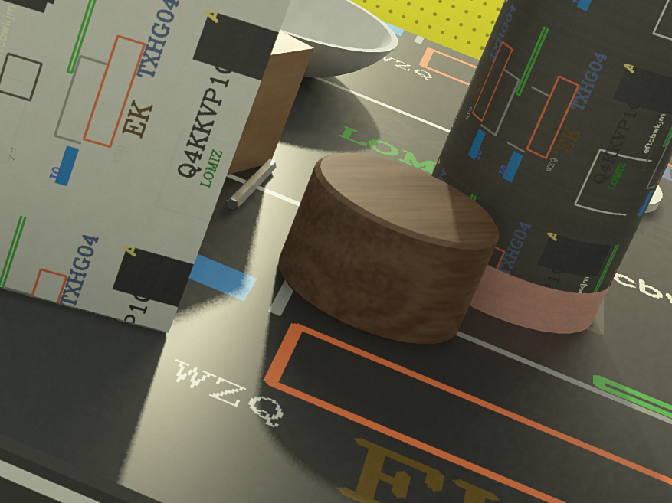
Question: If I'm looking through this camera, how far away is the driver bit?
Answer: Roughly 20.4 inches from the viewpoint.

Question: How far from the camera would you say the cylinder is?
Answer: 17.4 inches, roughly.

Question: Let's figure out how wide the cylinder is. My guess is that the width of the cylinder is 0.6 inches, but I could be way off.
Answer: roughly 2.2 inches

